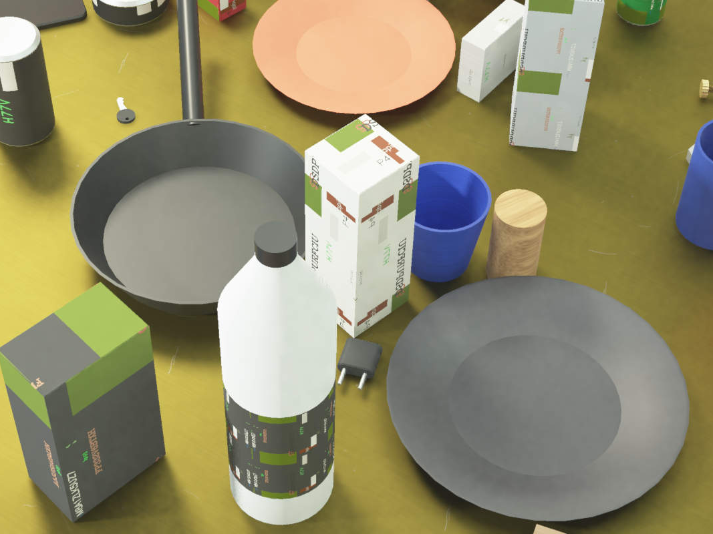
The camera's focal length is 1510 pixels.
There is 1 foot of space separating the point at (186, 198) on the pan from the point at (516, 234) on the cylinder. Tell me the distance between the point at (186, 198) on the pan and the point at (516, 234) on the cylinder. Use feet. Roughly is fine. 1 foot
